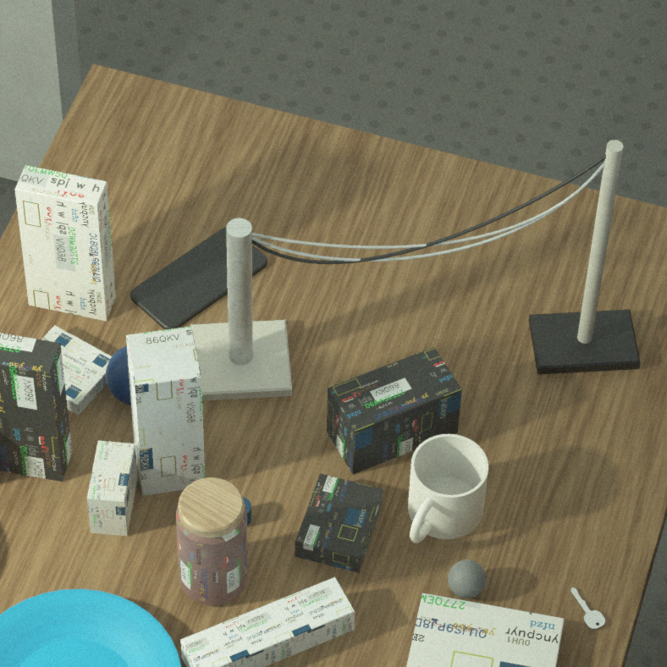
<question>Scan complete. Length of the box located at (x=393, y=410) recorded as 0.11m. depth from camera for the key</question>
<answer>1.93m.</answer>
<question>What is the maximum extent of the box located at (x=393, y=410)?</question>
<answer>0.11m.</answer>
